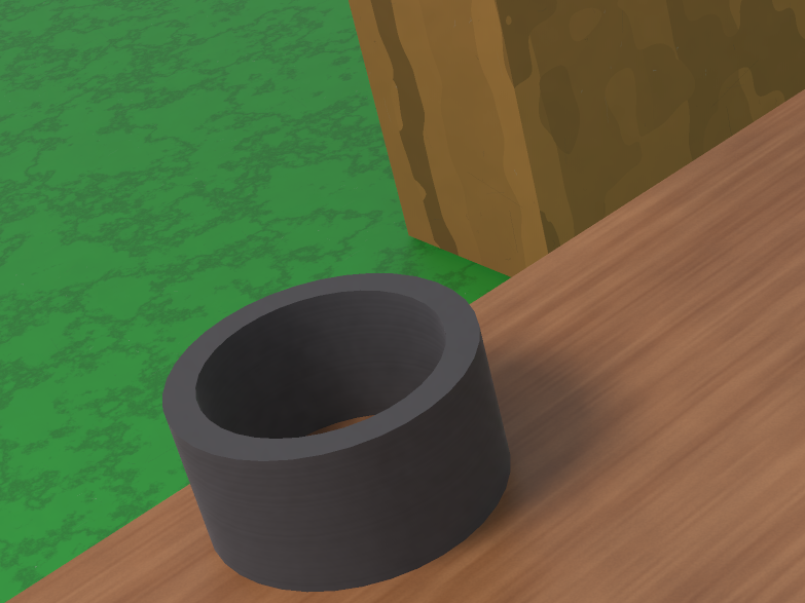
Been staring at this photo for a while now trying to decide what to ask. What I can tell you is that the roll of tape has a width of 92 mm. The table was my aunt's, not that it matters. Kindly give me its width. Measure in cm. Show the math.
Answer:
Physical size ≈ 9.2 cm (your figure)
So the width is 9.2 cm.
